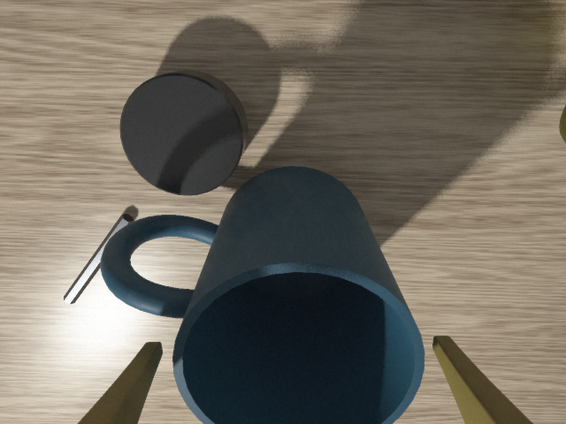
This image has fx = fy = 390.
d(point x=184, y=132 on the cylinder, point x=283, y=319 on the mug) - 0.103 meters
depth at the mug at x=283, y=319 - 0.197 meters
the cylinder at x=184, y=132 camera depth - 0.161 meters
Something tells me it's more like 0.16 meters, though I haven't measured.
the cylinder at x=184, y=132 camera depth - 0.161 meters
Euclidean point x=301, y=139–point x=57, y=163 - 0.12 meters
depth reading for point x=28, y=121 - 0.183 meters
